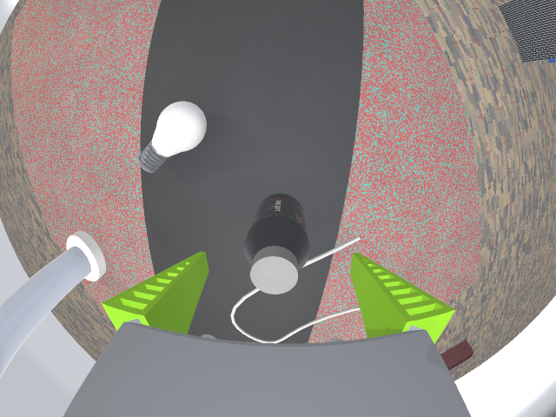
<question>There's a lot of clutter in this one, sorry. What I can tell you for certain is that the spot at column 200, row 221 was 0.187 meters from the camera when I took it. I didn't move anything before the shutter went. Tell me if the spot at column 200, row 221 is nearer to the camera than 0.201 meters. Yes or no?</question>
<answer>Yes.</answer>
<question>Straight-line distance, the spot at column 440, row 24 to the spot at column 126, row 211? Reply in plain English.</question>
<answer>I get 1.354 meters.</answer>
